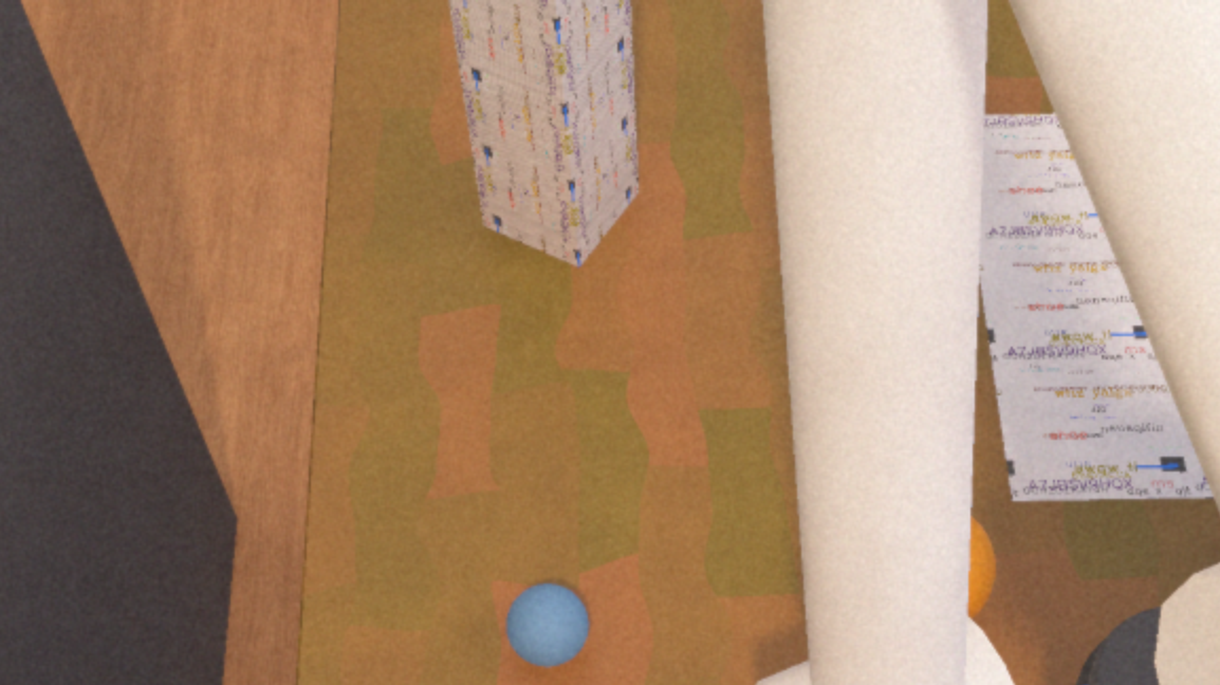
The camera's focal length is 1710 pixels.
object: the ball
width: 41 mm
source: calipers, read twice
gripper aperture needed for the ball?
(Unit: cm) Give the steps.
True size ≈ 4.1 cm, as given
Answer: 4.1 cm
